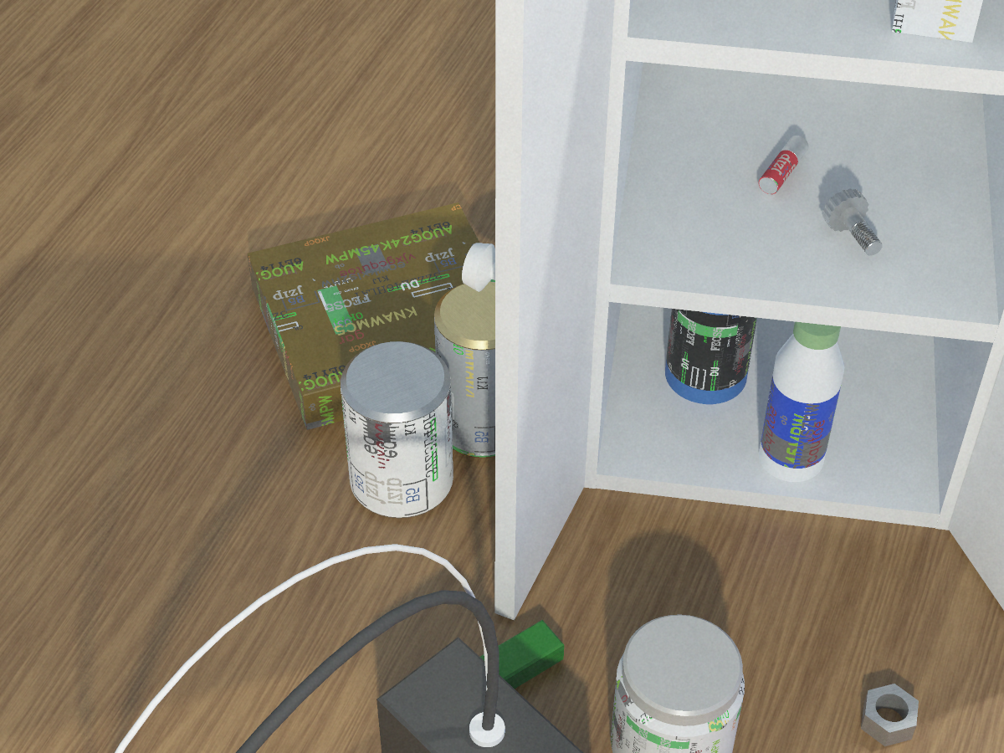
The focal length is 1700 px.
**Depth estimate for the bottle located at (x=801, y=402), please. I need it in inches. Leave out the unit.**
44.8

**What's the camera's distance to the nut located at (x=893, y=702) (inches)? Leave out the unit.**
42.8

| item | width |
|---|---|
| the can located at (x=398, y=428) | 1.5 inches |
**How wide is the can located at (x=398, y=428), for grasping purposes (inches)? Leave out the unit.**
1.5

